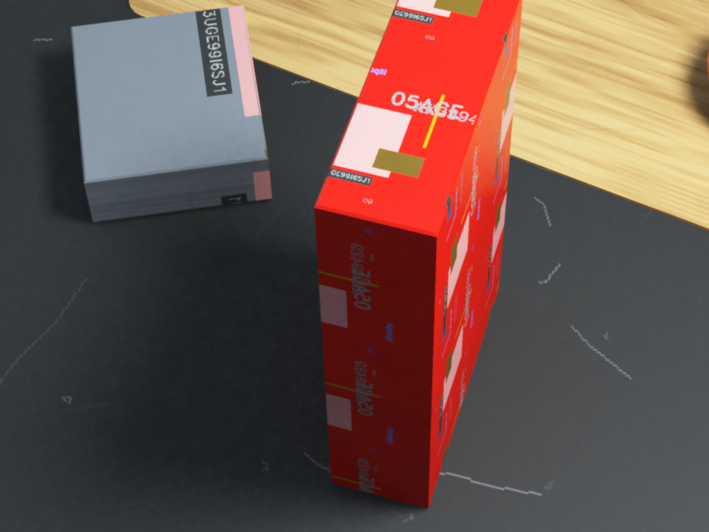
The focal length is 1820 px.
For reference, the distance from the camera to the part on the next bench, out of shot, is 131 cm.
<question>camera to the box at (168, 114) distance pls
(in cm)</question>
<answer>72 cm</answer>
